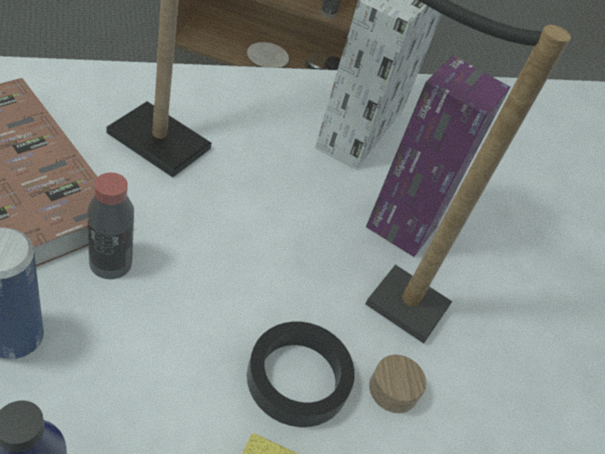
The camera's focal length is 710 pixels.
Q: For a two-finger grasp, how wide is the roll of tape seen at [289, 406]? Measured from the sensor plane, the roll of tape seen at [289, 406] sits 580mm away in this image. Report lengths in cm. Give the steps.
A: Depth = 58.0 cm, as given
Endpoints: (252, 350), (347, 397)
Span in the image = √((347 - 252)² + (397 - 350)²) = 106 px
Physical span = depth · span in the image / focal length = 58.0 · 106 / 710 = 8.7 cm
